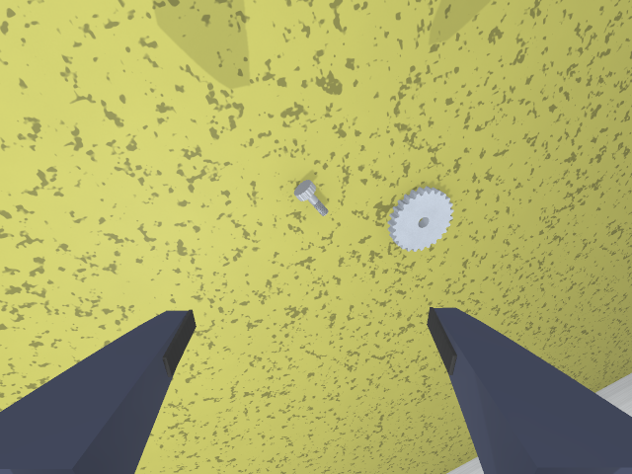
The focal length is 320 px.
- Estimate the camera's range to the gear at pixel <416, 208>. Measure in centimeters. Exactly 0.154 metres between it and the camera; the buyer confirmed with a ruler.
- 15.4cm.
